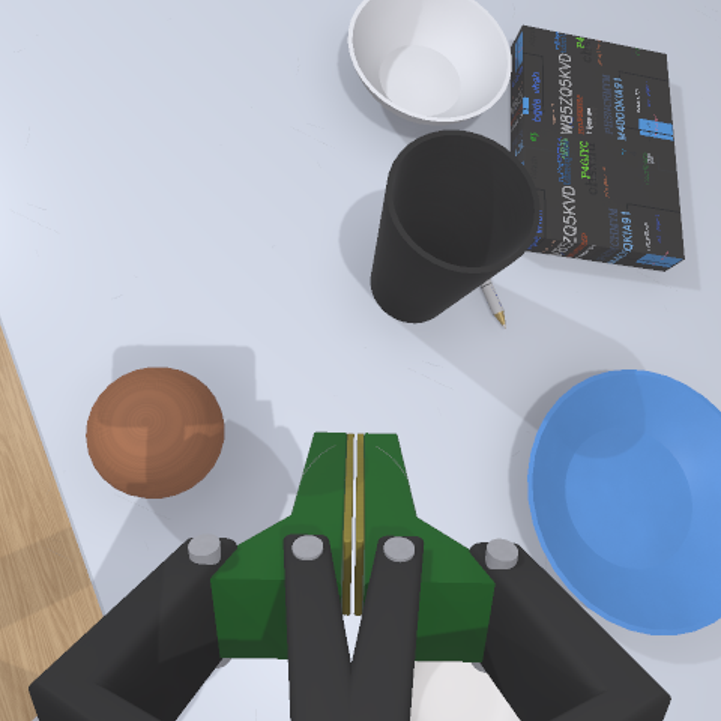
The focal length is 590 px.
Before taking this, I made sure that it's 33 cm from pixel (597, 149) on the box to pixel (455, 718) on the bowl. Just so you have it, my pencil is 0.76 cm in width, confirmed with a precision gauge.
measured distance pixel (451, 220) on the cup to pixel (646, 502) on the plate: 19 cm
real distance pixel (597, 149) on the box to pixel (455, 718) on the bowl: 33 cm
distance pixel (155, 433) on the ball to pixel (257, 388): 7.8 cm
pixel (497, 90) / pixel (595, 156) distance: 7.3 cm
